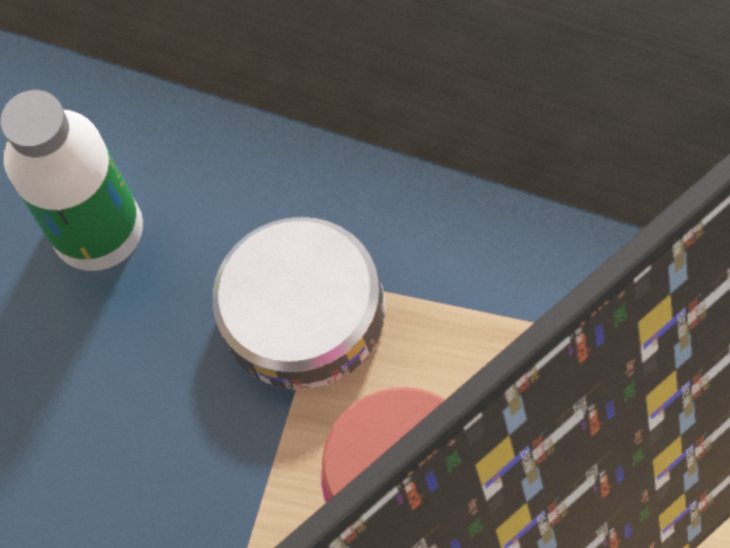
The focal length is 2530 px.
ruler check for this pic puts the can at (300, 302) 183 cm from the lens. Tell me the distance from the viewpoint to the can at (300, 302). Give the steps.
Depth ≈ 183.0 cm (as stated)
There's nothing to calculate: the depth is 183.0 cm.
